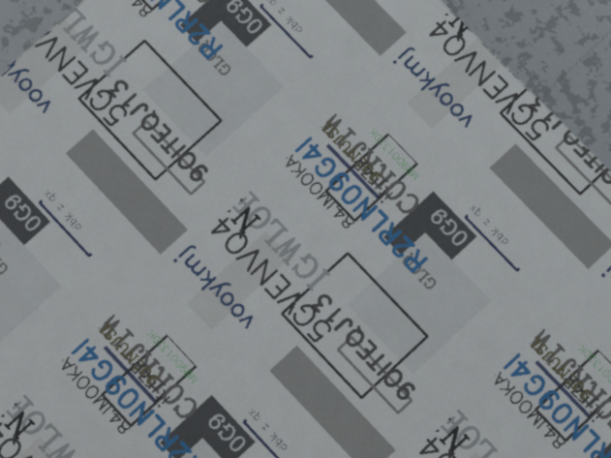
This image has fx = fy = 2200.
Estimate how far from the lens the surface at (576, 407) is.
53.9 cm.
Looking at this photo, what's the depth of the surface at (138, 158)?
55.2 cm.
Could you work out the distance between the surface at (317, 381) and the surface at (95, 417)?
5.5 cm.
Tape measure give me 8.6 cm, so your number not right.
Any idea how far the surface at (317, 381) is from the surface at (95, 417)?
8.6 cm.
